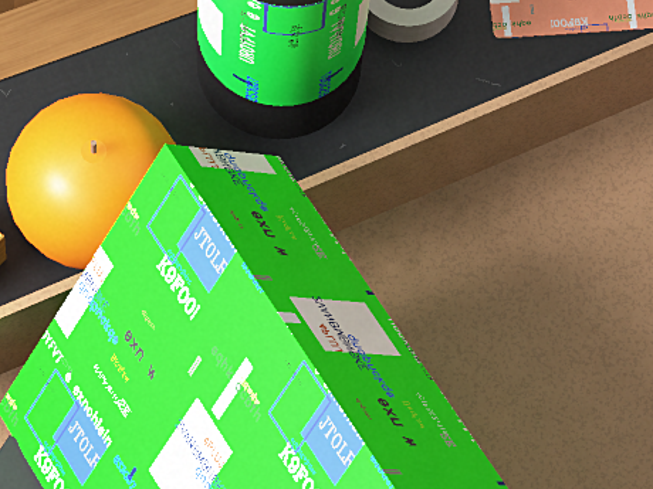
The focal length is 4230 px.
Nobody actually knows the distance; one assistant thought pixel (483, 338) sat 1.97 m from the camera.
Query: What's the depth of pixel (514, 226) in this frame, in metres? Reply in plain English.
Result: The z-distance from the camera to pixel (514, 226) is 1.92 m.
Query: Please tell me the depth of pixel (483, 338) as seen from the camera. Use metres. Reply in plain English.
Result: Along the camera's viewing axis, pixel (483, 338) is 1.9 m out.
